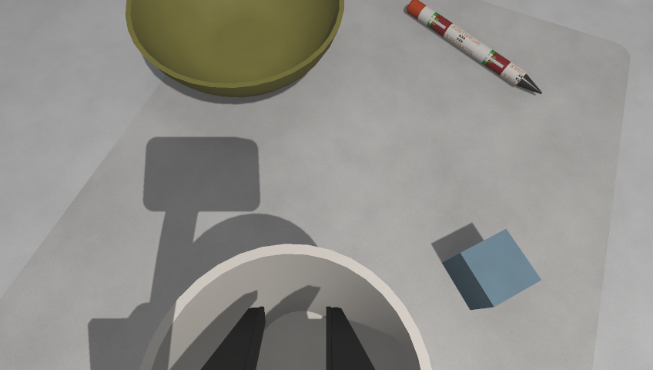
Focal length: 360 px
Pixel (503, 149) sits 23.7 cm from the camera.
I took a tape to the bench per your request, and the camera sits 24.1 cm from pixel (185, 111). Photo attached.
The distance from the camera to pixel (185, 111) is 24.1 cm.
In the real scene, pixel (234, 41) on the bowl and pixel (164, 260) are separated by 16 cm, point to point.
